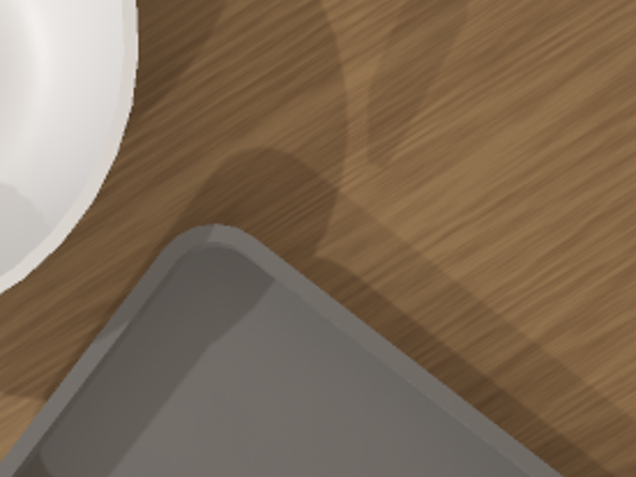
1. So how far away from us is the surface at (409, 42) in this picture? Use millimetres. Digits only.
228
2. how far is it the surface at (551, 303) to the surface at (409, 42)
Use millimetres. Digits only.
72
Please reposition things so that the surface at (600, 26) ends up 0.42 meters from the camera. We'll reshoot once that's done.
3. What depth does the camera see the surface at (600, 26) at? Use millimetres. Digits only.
231
